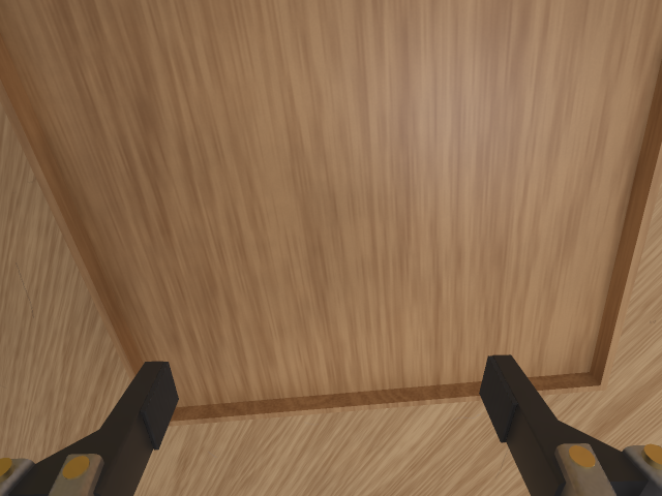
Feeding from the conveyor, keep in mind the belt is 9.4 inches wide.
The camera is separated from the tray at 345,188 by 6.7 inches.
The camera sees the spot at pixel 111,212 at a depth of 6.9 inches.
